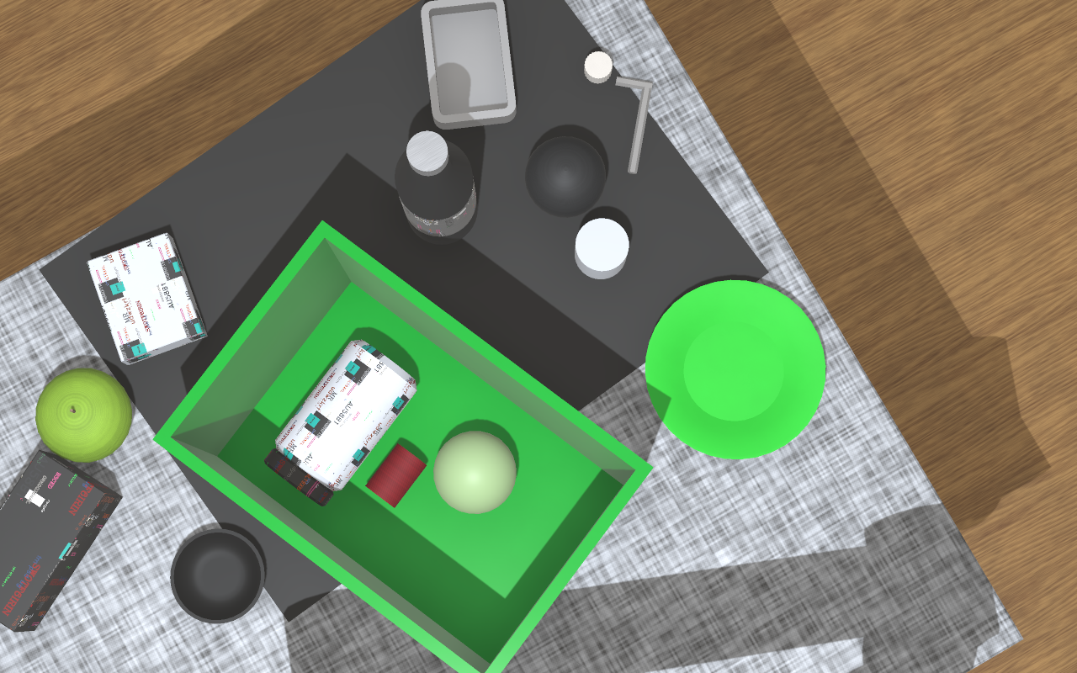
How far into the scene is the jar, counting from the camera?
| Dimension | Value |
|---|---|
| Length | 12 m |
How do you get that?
12 m can't be right, so I'll go by the picture.
Real span ≈ 12.5 cm
Edges: (293, 485), (389, 359)
Apparent span = √((389 - 293)² + (485 - 359)²) = 158 px
Focal length ≈ 2070 px
Depth = focal length · real span / apparent span = 2070 · 12.5 / 158 = 163.8 cm
